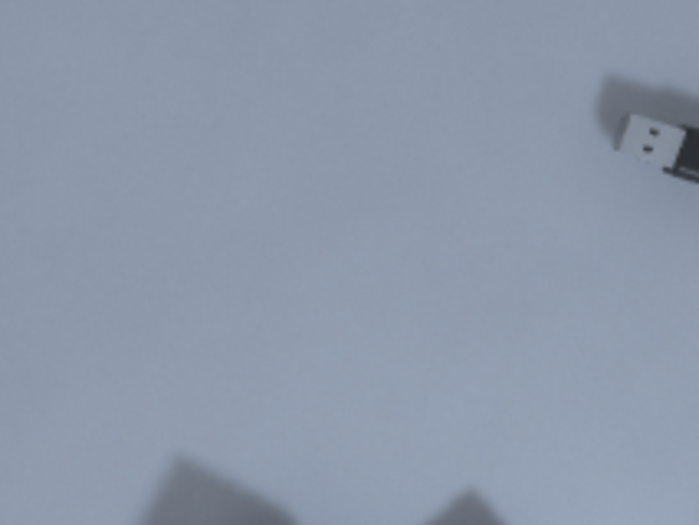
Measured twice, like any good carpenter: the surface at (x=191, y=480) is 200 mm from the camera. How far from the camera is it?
200 mm
